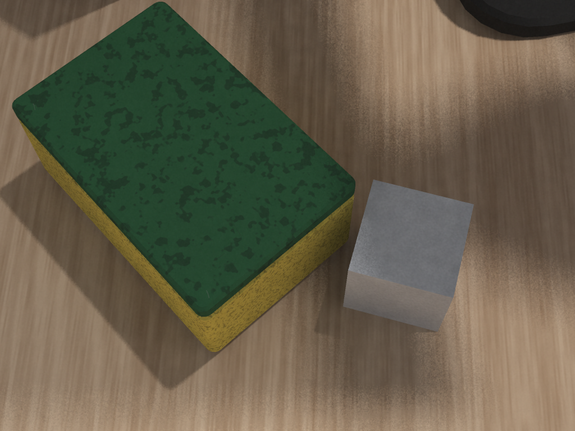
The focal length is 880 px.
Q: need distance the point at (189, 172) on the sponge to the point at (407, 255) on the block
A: 6.5 cm
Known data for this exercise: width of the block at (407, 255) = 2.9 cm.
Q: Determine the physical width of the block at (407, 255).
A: 2.9 cm
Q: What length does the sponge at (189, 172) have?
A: 9.3 cm
